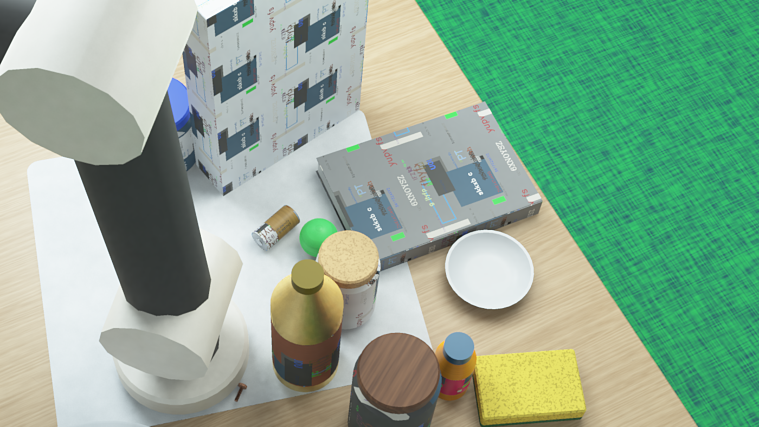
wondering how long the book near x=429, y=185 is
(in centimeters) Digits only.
21.7
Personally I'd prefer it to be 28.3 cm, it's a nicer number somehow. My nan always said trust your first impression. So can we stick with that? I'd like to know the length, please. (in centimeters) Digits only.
21.7
